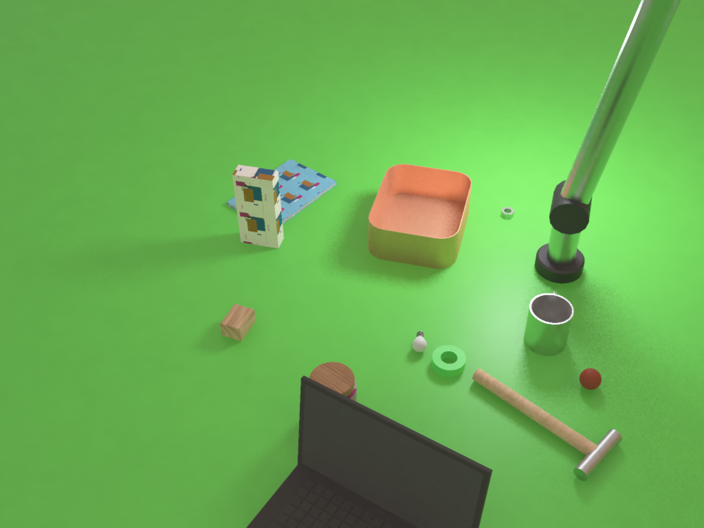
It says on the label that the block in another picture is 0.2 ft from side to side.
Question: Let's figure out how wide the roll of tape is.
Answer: Close to 0.2 ft.

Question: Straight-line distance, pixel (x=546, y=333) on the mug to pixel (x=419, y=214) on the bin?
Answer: Around 1.6 ft.

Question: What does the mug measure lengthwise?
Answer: 0.4 ft, roughly.

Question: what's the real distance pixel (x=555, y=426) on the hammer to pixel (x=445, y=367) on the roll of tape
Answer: roughly 0.7 ft

